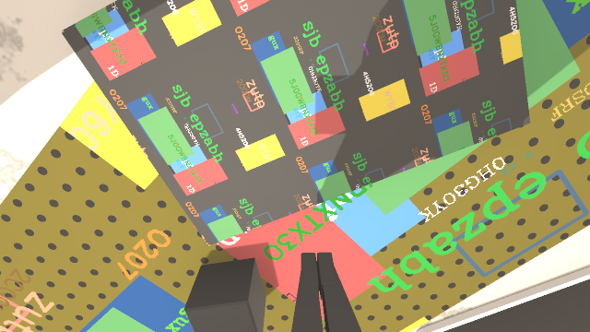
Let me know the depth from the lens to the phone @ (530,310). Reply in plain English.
I'd say 0.212 m.
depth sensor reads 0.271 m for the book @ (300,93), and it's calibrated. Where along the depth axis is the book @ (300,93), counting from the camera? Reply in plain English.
0.271 m, as you mentioned.
